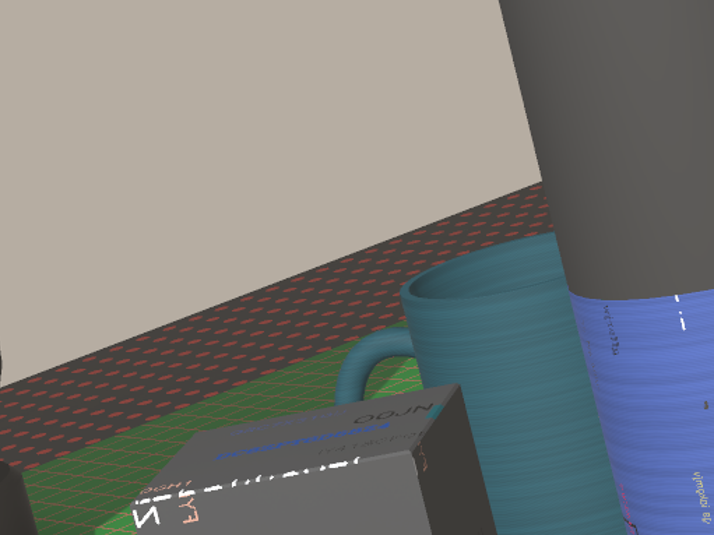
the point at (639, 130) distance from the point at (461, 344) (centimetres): 30
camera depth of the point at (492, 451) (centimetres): 117.5
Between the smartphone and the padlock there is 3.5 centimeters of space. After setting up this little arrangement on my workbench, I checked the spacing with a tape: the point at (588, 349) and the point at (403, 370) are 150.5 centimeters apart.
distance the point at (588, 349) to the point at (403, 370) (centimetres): 150.5
